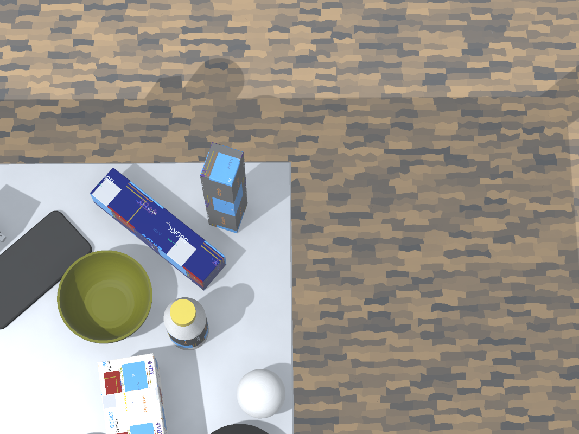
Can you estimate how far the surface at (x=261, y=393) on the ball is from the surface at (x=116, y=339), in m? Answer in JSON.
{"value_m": 0.19}
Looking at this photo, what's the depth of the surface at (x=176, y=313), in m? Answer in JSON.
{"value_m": 1.45}
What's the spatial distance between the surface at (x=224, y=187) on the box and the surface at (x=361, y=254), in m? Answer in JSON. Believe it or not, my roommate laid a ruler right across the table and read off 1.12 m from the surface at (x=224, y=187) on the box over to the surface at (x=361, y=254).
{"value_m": 1.12}
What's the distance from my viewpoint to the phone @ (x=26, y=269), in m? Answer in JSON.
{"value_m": 1.57}
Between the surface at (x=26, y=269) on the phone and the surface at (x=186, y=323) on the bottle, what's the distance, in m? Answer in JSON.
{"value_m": 0.25}
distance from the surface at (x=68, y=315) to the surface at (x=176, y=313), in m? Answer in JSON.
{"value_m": 0.16}
